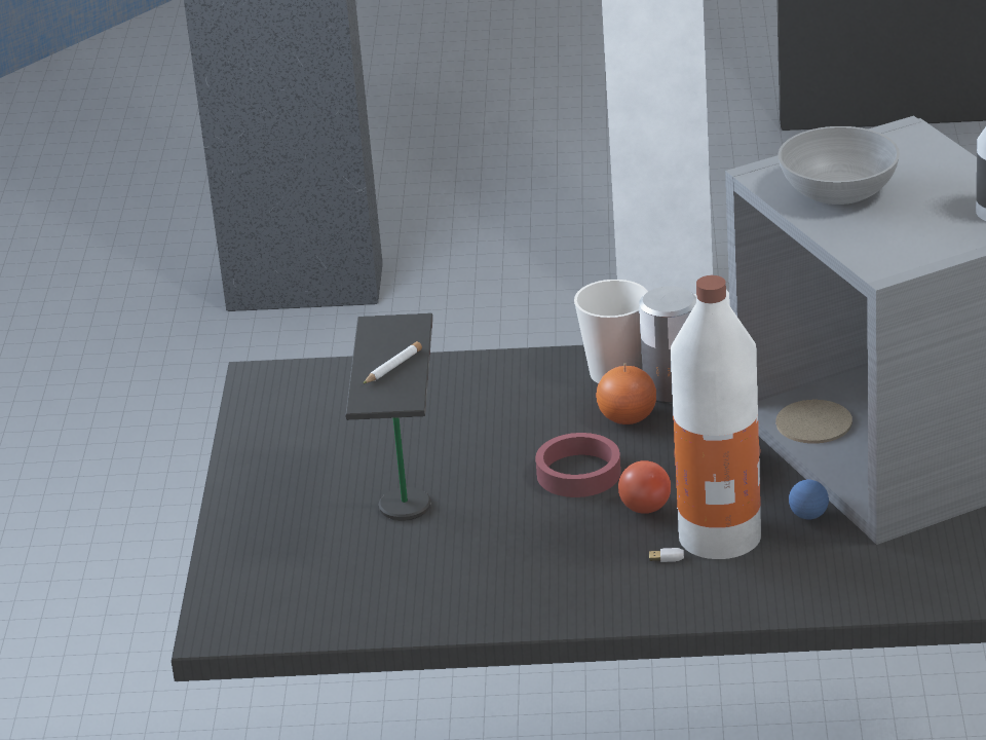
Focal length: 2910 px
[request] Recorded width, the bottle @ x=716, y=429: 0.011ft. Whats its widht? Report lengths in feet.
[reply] I think there's been a mix-up: it looks like 0.3ft, not 0.011ft.
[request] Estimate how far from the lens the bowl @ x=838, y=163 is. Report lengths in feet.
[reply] It's about 10.3ft away.
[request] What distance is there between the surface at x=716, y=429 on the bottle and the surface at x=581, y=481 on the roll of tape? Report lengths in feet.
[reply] ~0.8ft
